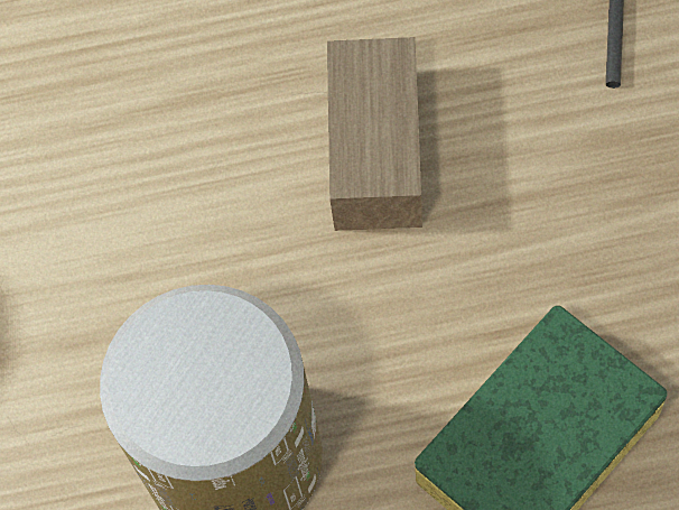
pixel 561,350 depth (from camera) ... 0.711 m
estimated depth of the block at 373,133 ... 0.747 m
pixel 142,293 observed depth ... 0.762 m
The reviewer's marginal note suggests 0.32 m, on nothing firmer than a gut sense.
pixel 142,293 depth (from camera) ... 0.762 m
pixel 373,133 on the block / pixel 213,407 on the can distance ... 0.171 m
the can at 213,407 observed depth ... 0.626 m
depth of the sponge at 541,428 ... 0.699 m
